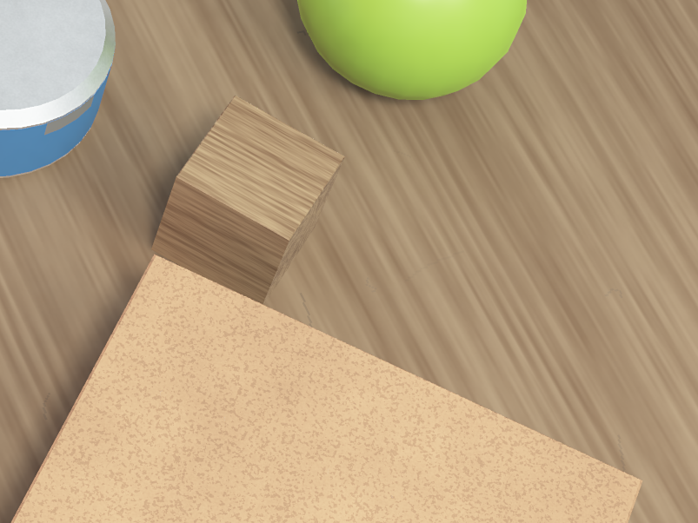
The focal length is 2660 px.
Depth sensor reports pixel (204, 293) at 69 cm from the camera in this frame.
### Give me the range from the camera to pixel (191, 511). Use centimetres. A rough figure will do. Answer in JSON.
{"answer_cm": 65}

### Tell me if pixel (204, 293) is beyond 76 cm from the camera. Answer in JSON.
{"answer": false}

